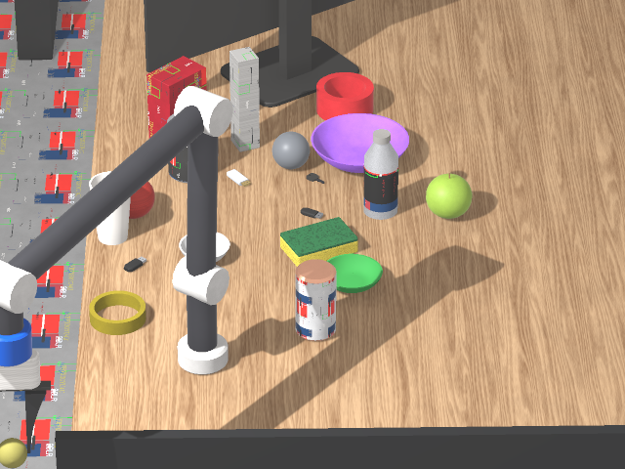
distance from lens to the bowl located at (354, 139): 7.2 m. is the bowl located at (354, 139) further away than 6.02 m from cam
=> Yes
